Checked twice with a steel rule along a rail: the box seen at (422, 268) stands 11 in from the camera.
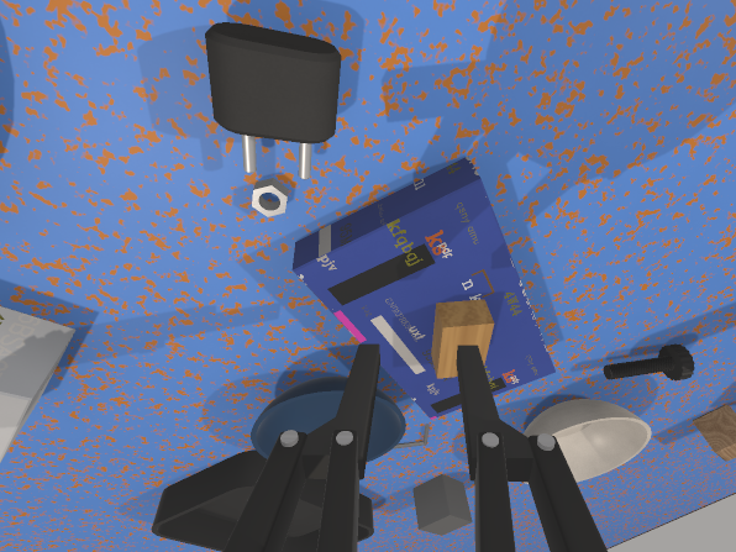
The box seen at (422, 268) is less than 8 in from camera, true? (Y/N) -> N
